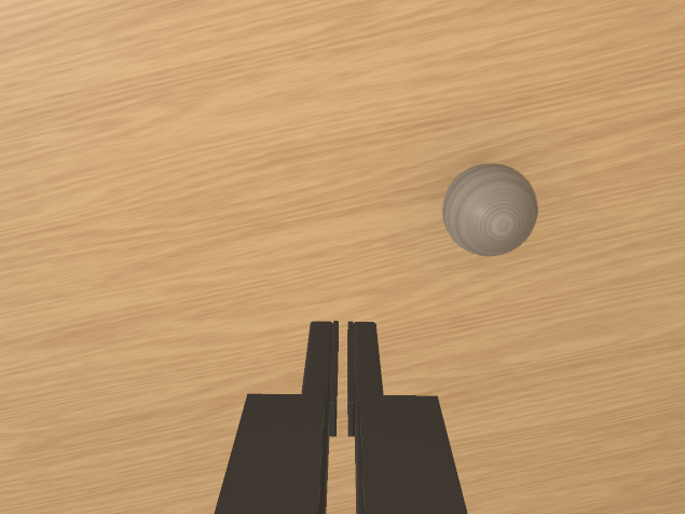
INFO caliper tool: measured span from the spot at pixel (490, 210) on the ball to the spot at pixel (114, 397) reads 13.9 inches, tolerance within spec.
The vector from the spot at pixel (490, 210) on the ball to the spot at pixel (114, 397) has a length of 13.9 inches.
